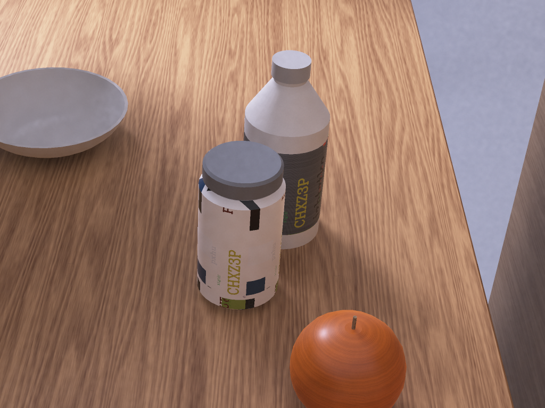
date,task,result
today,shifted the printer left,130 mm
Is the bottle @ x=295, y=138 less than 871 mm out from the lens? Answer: yes
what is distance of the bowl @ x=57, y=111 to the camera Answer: Close to 964 mm.
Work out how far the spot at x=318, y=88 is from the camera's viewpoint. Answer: About 1036 mm.
